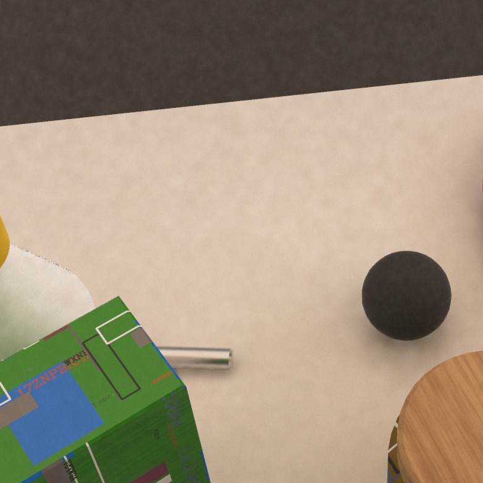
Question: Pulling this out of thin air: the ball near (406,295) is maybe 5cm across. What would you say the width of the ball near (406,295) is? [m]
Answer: Probably around 0.042m.

